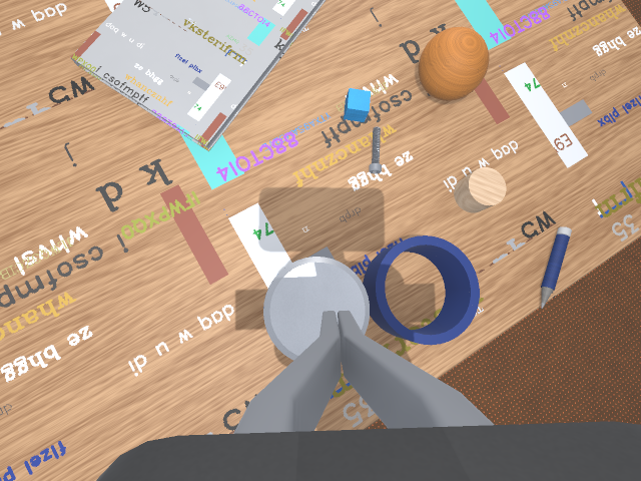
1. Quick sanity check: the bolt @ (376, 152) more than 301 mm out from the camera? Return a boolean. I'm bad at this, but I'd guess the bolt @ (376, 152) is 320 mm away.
True
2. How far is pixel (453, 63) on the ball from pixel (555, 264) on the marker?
222 mm
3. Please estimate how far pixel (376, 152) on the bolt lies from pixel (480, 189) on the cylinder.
107 mm
